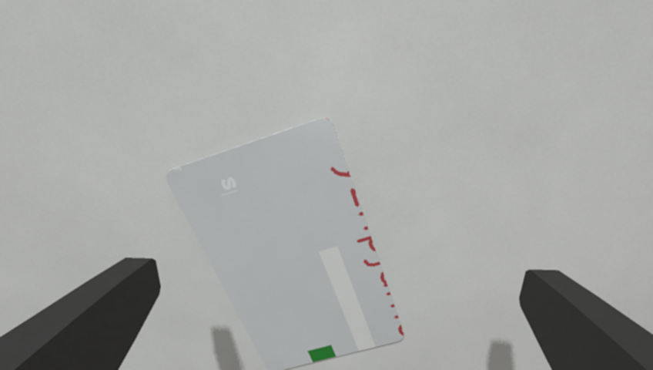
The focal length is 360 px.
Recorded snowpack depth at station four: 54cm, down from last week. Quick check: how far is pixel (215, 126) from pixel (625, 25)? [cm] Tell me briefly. My estimate is 11.3 centimeters.
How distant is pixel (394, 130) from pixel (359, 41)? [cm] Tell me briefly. That's roughly 2.6 centimeters.
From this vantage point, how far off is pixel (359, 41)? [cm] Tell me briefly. Looks like 9.7 centimeters.
